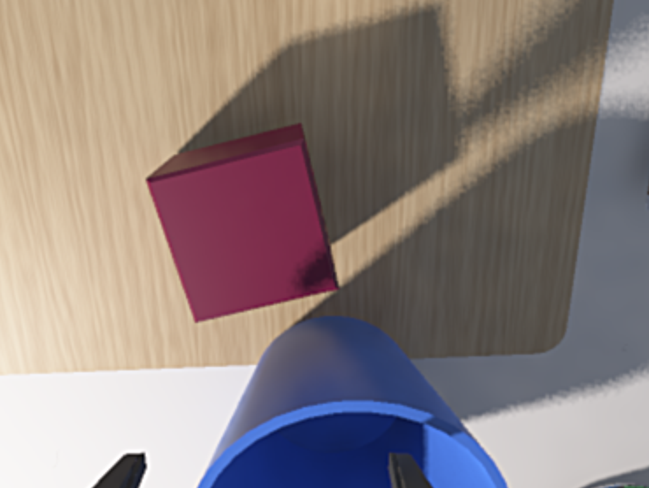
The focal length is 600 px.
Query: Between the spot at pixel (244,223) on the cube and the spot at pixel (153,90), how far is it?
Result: 0.064 m
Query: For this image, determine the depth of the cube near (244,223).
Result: 0.167 m
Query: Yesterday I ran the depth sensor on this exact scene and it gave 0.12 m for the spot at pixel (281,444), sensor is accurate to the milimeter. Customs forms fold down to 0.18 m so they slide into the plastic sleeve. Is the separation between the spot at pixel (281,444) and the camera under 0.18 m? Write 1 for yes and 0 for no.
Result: 1
